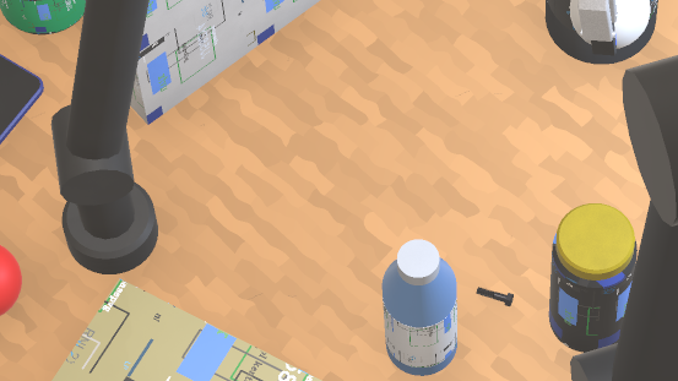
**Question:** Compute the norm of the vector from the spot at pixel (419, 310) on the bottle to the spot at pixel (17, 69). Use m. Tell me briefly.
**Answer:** roughly 0.4 m

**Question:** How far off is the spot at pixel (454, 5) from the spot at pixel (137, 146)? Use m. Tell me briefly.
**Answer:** I'd say 0.3 m.

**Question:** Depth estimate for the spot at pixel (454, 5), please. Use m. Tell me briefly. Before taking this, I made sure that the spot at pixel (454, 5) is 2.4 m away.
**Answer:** It's 2.4 m away.

